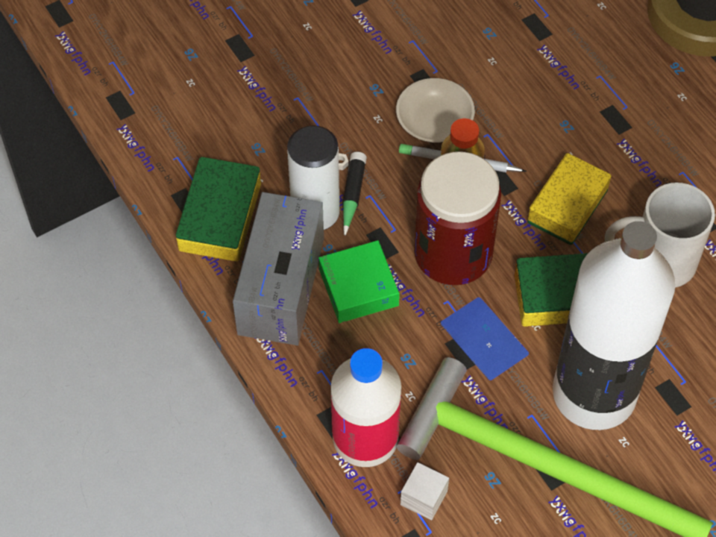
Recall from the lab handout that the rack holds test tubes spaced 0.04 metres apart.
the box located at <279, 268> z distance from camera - 1.68 metres.
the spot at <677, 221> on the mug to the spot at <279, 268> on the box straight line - 0.44 metres.
